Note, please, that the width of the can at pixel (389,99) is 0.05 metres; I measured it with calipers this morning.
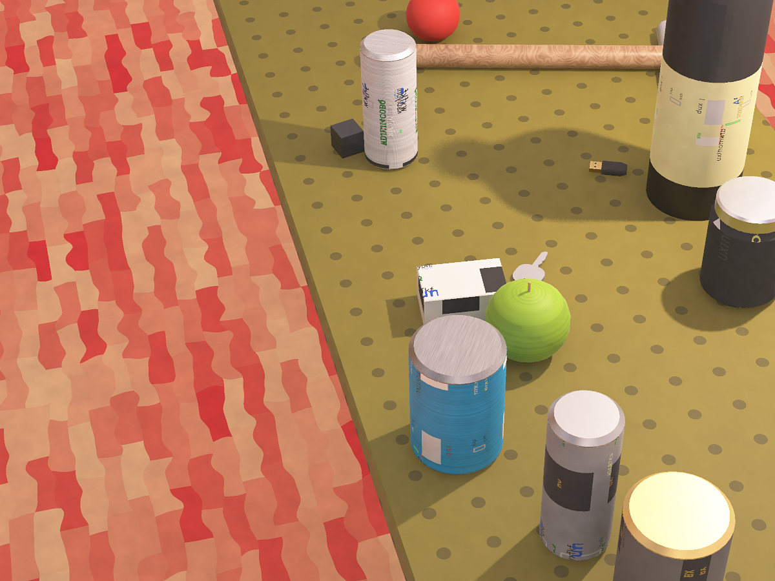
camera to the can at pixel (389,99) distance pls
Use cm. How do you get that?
Real span = 5.0 cm, as given
Opposite edges: (362, 100), (416, 98)
Span in the image = √((416 - 362)² + (100 - 98)²) = 54 px
Focal length ≈ 1420 px
Distance from the camera = focal length · real span / span in the image = 1420 · 5.0 / 54 = 131.5 cm
